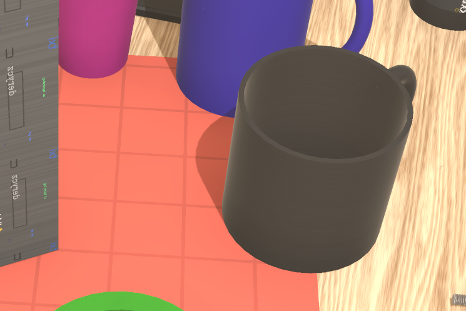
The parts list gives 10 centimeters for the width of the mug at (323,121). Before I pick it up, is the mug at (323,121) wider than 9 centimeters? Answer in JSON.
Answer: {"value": true}
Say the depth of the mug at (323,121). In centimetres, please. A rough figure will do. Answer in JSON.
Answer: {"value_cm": 81}
